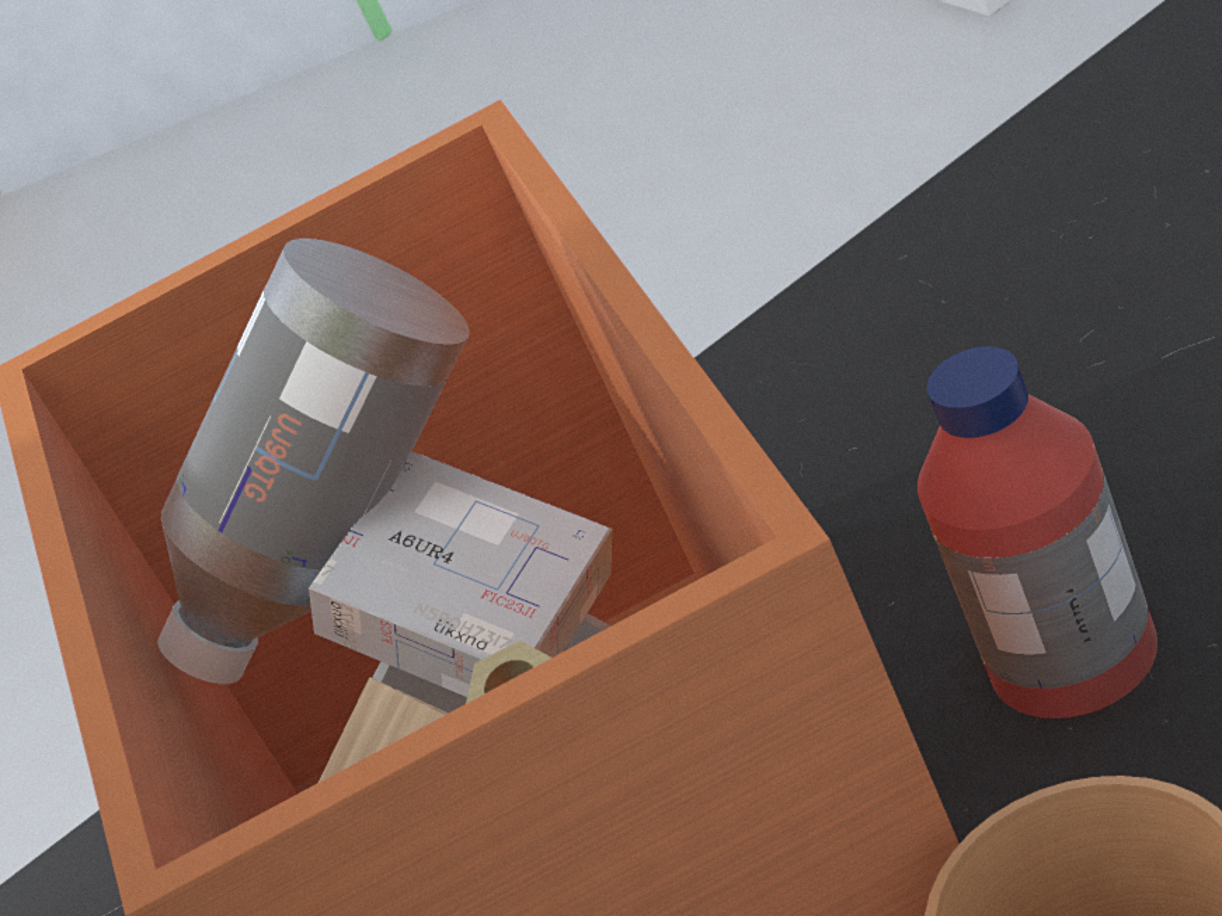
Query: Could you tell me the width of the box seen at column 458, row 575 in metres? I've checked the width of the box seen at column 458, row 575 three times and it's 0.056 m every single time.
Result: 0.056 m
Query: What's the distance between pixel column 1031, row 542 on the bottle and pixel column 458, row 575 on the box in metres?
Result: approximately 0.139 m
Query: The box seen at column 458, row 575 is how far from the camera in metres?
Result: approximately 0.568 m
